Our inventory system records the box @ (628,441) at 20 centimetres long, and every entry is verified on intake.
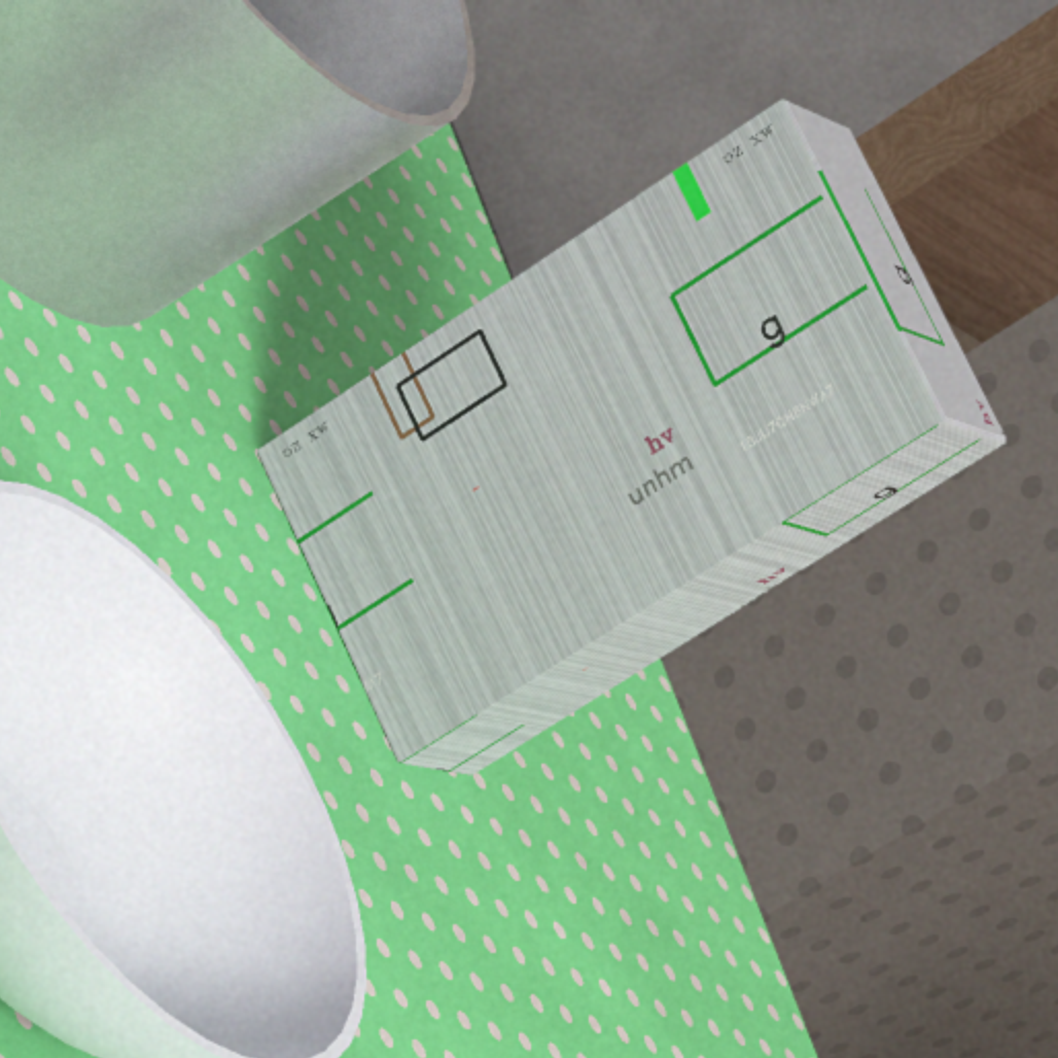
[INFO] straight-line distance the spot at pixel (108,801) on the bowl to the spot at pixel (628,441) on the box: 24 centimetres
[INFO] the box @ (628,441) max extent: 20 centimetres
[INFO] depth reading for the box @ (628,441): 150 centimetres
